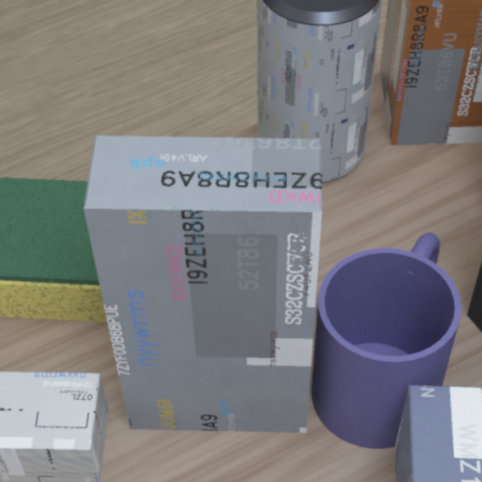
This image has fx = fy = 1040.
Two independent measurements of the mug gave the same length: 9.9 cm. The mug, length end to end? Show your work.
True size = 9.9 cm (from the question)
There's nothing to calculate: the length is 9.9 cm.
